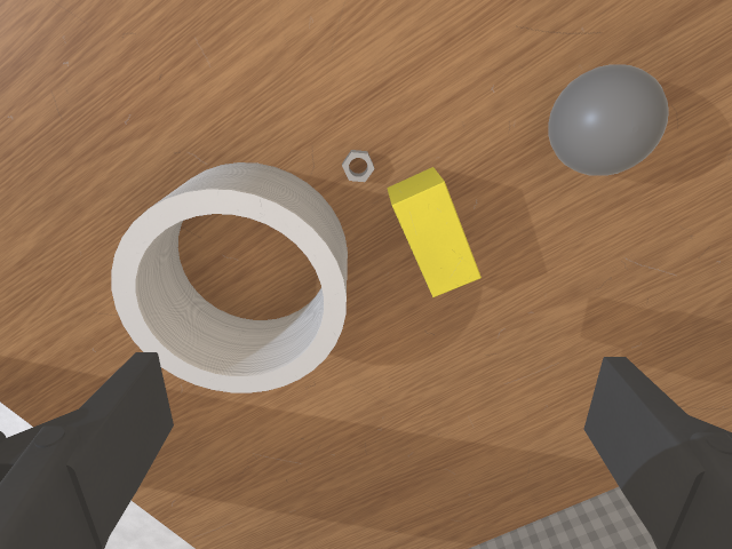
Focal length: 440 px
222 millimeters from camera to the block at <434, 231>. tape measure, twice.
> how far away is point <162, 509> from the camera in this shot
That's 355 millimeters.
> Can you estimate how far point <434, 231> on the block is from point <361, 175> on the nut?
It comes to 50 millimeters.
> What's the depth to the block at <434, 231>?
The answer is 222 millimeters.
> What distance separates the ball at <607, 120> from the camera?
The camera is 189 millimeters from the ball at <607, 120>.
